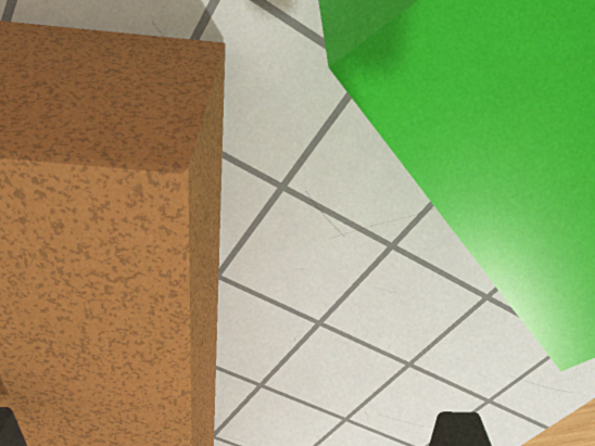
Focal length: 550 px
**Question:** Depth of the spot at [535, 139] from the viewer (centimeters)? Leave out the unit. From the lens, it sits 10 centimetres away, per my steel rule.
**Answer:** 10

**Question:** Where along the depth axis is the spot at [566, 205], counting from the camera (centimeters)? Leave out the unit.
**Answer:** 11

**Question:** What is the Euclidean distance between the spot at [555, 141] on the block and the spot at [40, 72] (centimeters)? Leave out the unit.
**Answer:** 10

